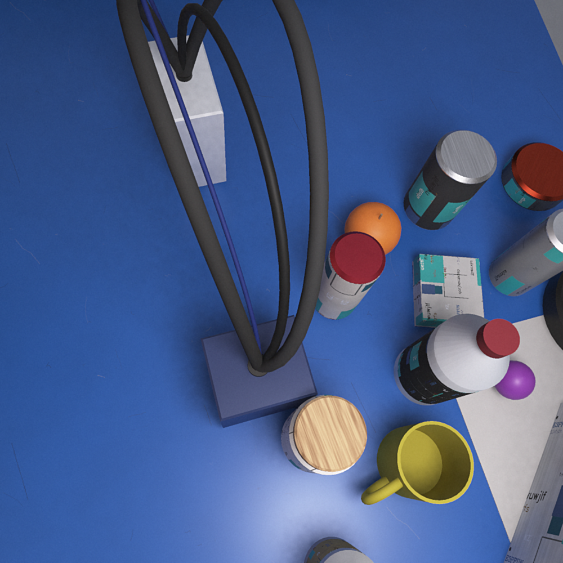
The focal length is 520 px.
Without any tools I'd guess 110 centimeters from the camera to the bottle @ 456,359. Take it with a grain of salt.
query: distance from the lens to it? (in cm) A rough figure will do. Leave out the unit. 44
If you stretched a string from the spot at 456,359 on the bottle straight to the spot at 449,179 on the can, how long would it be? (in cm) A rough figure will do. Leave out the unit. 20
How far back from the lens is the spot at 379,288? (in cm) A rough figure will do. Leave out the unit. 61
